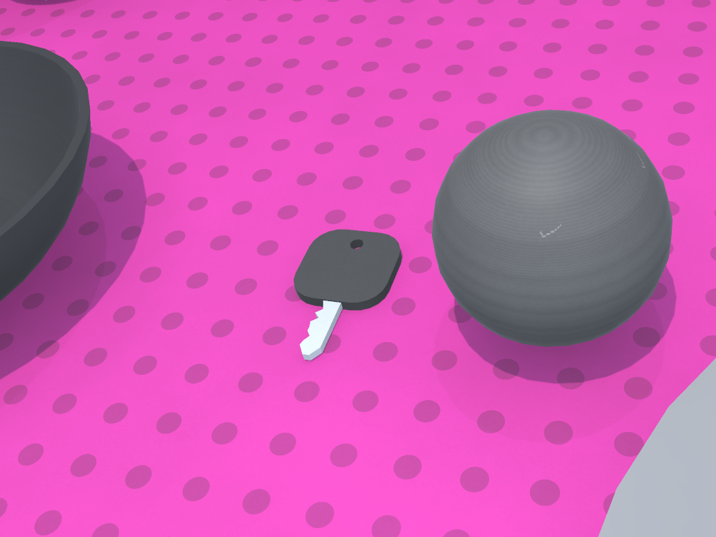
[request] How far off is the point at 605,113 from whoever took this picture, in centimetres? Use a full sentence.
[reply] Seen from the camera, the point at 605,113 lies at a depth of 29.1 cm.
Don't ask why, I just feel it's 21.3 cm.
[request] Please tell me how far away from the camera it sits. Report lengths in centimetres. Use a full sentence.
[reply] The camera sees the point at 605,113 at a depth of 29.1 cm.
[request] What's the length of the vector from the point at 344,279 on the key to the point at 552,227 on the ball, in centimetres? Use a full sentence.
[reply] As the crow flies, the point at 344,279 on the key to the point at 552,227 on the ball is 8 cm.
